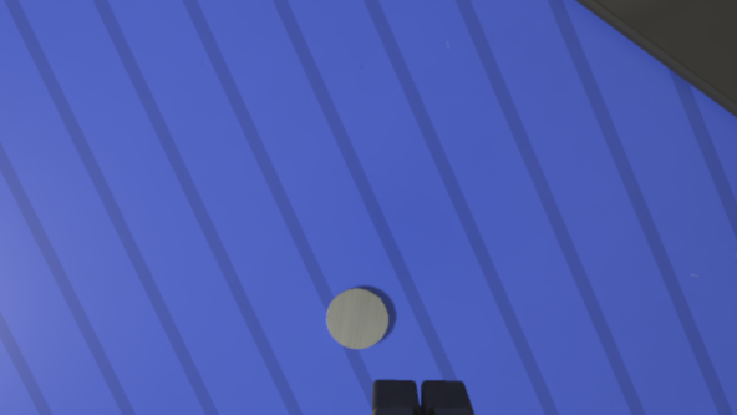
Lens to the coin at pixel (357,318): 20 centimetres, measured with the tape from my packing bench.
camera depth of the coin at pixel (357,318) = 20 centimetres
